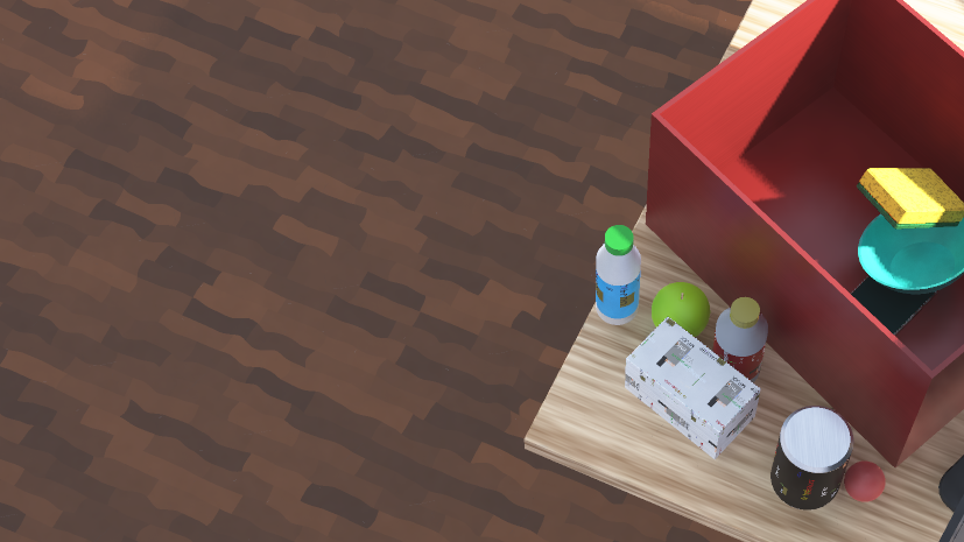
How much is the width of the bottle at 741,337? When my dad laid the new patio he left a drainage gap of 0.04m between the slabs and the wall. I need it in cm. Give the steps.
Depth ≈ 176.9 cm
Opposite edges: (714, 332), (765, 342)
Apparent size = √((765 - 714)² + (342 - 332)²) = 52 px
Focal length ≈ 1700 px
Real size = depth × apparent size / focal length = 176.9 × 52 / 1700 = 5.4 cm
